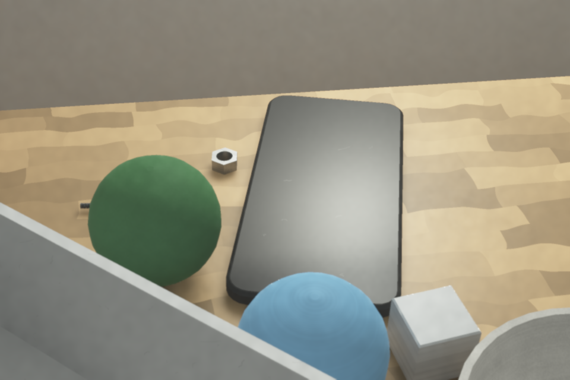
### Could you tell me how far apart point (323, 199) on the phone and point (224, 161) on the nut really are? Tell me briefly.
Around 59 millimeters, point to point.

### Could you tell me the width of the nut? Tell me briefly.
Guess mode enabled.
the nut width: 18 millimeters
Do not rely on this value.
Maybe 13 millimeters.

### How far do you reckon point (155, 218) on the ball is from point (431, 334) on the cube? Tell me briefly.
Estimated: 116 millimeters.

